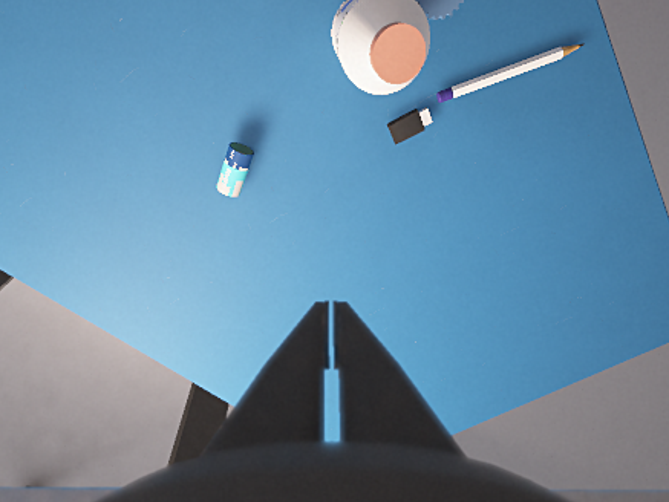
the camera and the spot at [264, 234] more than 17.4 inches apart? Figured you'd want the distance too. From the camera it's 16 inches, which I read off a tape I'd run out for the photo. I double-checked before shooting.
nope
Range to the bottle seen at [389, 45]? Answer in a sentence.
The z-distance from the camera to the bottle seen at [389, 45] is 7.5 inches.
